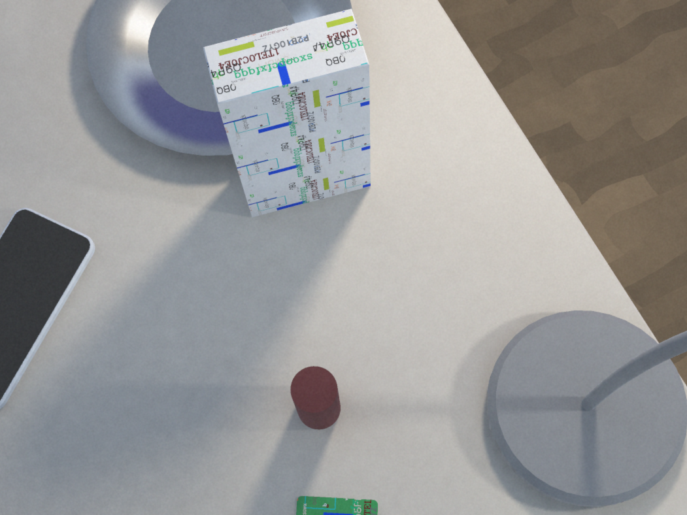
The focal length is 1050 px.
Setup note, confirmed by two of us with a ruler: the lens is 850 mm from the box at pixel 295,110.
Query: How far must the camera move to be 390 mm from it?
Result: That would be 460 mm.
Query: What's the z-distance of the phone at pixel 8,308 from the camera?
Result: That's 999 mm.
